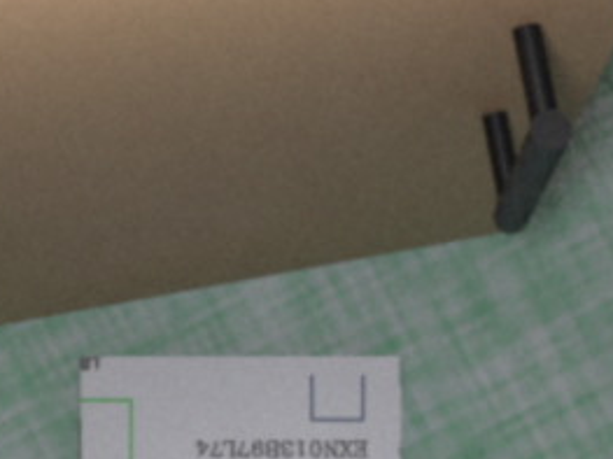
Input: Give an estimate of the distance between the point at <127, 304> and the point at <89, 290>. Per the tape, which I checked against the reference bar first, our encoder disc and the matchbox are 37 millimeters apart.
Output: ~53 millimeters
